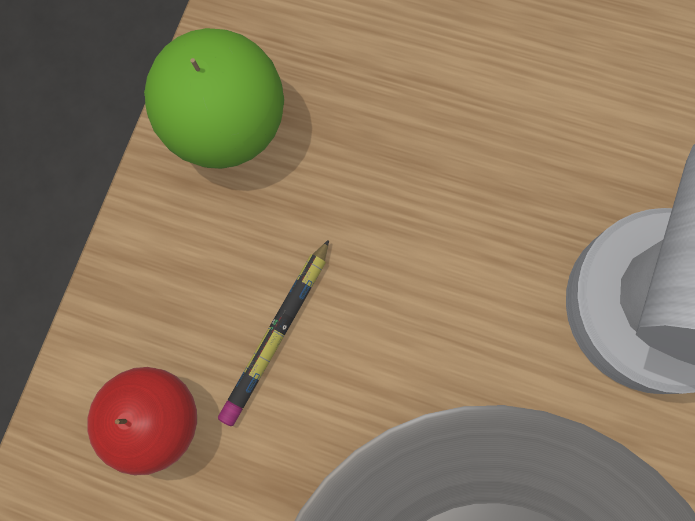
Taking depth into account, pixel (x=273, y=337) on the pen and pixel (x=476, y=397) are 5 inches apart.
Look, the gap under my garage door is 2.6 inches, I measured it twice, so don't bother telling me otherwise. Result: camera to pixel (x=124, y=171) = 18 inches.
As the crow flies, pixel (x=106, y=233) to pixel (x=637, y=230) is 13 inches.
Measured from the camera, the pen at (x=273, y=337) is 16 inches away.
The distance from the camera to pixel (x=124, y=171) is 18 inches.
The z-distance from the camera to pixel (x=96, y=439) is 15 inches.
